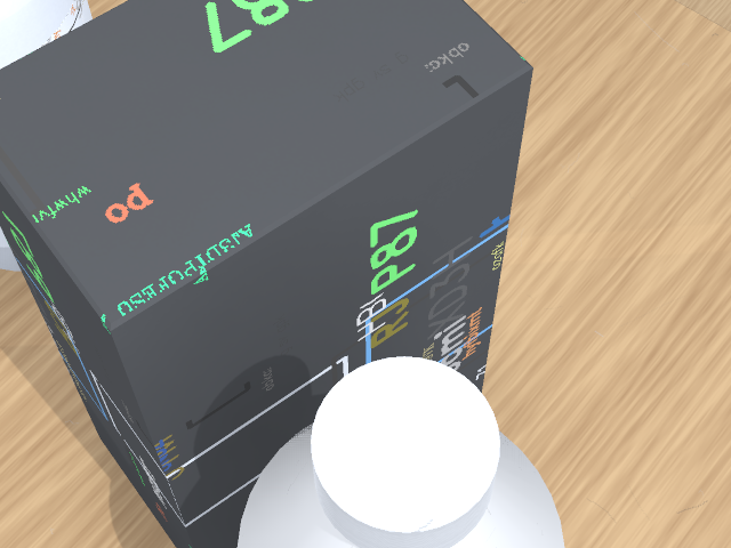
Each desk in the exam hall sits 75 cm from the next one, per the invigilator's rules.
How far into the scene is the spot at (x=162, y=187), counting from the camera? 24 cm.
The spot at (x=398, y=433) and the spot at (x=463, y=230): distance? 9 cm.
